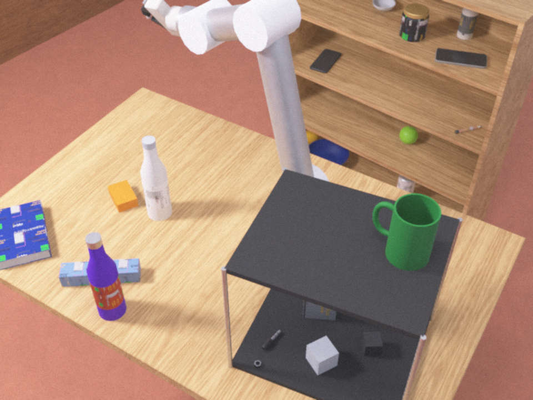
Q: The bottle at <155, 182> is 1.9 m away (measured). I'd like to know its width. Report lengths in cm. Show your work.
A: Distance ≈ 190.0 cm, as given
Edges: (141, 180), (167, 176)
Size in the image = sqrt((167 - 141)^2 + (180 - 176)^2) = 26 px
Focal length ≈ 660 px
Actual size = distance * size in the image / focal length = 190.0 * 26 / 660 = 7.5 cm
